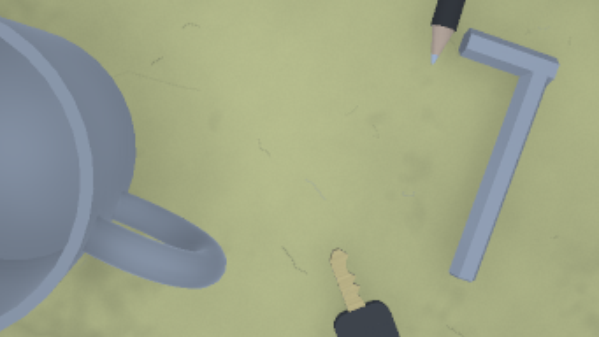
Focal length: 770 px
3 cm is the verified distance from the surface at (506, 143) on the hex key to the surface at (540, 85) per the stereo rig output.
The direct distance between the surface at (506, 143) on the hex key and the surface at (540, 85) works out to 3 cm.
